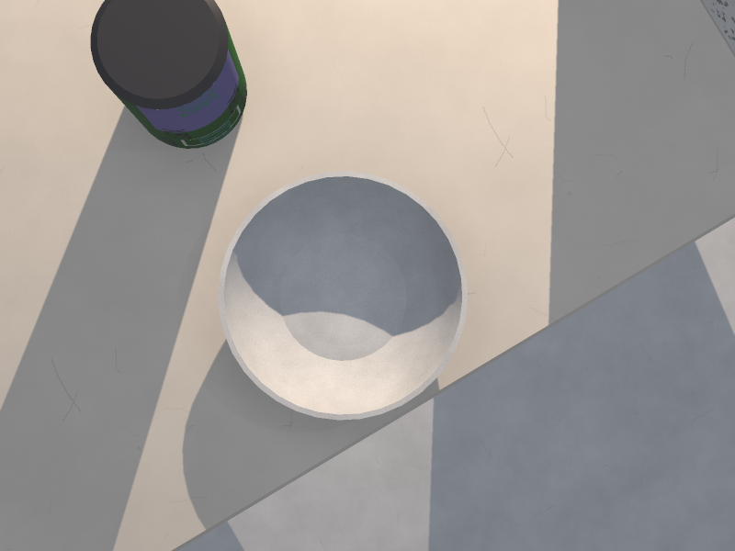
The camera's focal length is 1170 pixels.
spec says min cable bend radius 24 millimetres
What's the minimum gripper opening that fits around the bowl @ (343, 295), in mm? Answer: 135 millimetres
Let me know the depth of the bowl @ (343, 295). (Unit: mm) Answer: 670 millimetres
